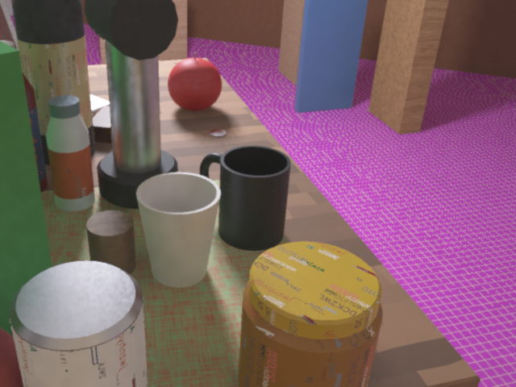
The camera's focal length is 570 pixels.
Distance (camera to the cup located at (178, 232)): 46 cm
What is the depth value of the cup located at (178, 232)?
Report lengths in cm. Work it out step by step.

Distance from the camera: about 46.0 cm, as given
There's nothing to calculate: the depth is 46.0 cm.
